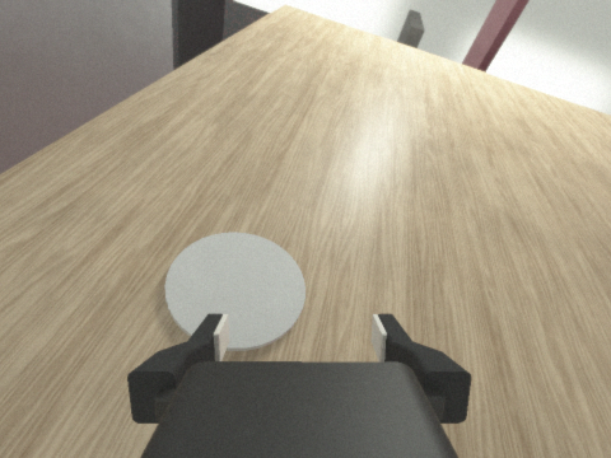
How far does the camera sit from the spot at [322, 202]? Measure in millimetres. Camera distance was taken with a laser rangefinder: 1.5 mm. About 312 mm, going by the photo. Is 1.5 mm a typo?
